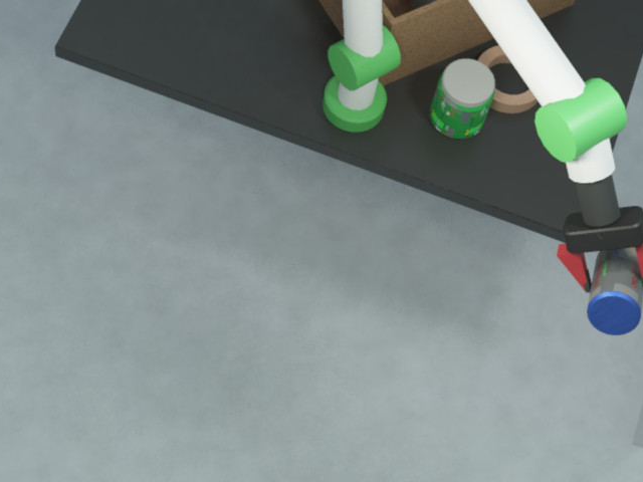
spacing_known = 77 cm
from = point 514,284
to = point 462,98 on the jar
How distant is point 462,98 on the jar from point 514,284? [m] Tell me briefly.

You said it's 0.77 m.

